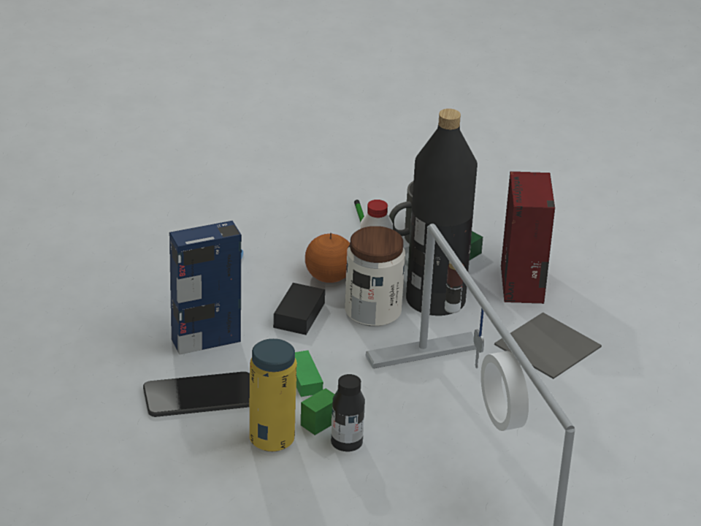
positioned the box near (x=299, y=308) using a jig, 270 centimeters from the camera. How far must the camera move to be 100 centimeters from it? 170 centimeters
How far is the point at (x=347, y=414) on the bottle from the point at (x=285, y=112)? around 86 centimeters
